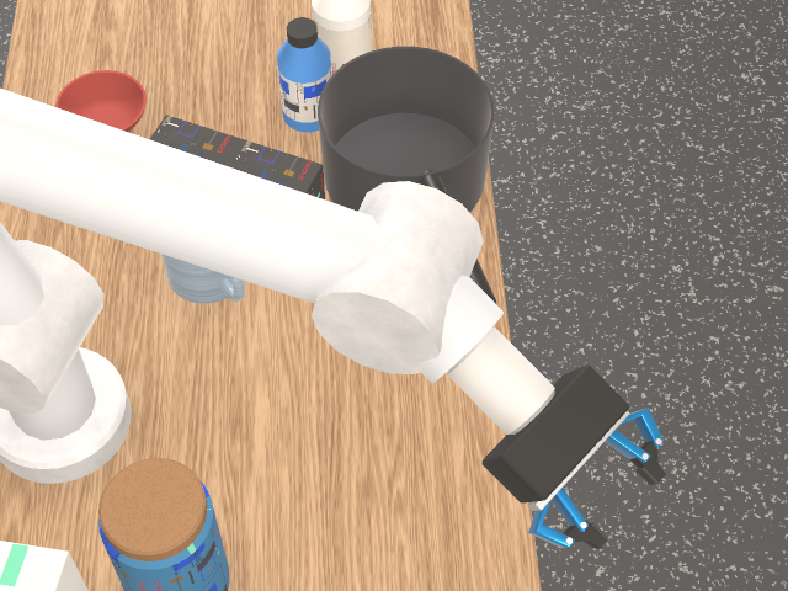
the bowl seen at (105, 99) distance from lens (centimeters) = 136.6
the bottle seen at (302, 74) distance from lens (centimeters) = 127.7
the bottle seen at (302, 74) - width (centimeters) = 5.2
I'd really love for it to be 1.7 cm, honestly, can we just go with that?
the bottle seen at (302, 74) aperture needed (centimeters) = 5.2
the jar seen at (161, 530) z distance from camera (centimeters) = 92.9
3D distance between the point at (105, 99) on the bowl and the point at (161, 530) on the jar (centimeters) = 59.3
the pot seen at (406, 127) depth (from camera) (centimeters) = 134.6
